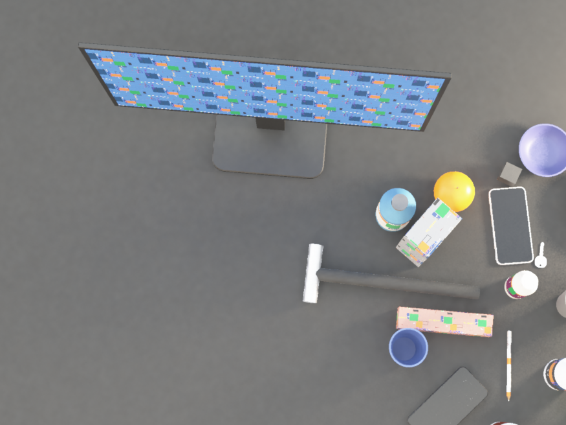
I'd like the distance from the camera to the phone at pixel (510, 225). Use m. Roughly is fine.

around 2.1 meters

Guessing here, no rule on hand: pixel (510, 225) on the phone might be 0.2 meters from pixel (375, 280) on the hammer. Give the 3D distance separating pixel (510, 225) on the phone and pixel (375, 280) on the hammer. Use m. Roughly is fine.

around 0.3 meters

